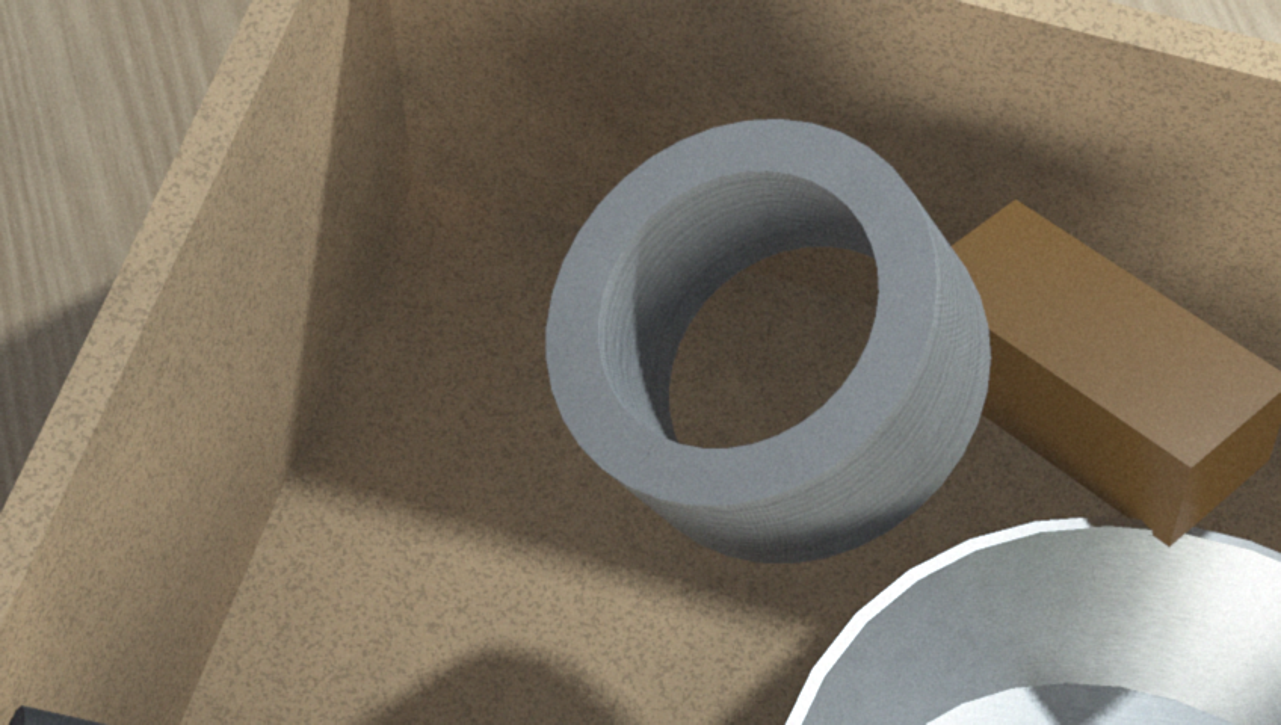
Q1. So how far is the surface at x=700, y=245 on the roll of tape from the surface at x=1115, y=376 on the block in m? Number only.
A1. 0.115

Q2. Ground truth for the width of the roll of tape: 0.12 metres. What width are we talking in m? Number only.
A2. 0.12

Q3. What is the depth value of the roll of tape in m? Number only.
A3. 0.697

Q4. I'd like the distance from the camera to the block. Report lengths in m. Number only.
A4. 0.669

